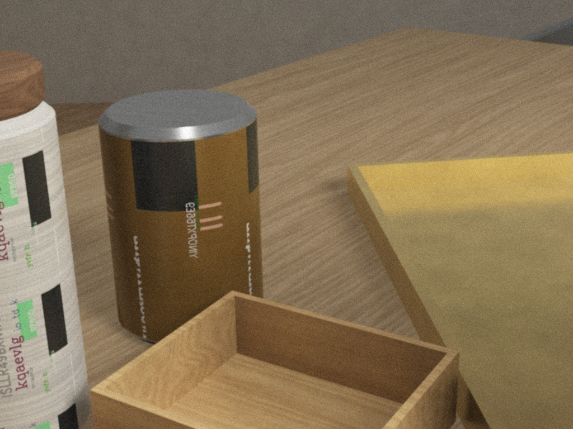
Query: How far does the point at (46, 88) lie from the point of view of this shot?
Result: Roughly 337.2 cm.
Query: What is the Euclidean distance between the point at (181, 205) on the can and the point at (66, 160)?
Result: Roughly 32.4 cm in a straight line.
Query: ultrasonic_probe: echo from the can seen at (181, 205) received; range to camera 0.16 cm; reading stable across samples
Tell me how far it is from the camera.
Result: About 41.5 cm, going by the photo. Is 0.16 cm a typo?
